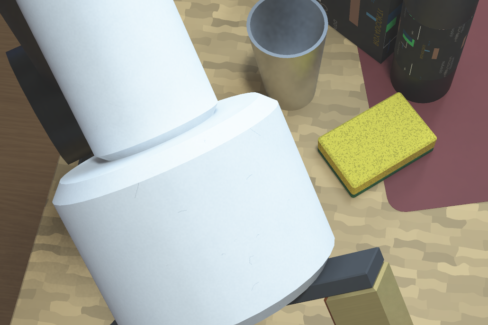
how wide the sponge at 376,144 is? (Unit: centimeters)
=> 6.3 centimetres
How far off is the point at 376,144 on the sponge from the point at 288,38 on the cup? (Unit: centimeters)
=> 12.8 centimetres
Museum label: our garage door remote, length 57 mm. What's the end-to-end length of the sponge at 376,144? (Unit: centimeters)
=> 9.5 centimetres
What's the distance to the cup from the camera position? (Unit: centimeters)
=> 66 centimetres
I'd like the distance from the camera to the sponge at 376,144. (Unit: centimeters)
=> 64.1 centimetres
